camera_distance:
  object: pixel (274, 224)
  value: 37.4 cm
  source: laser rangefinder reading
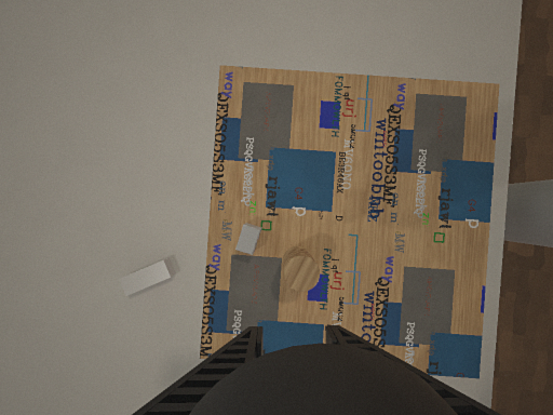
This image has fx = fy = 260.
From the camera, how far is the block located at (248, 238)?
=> 33.7 cm
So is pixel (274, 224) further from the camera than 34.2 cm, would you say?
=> yes
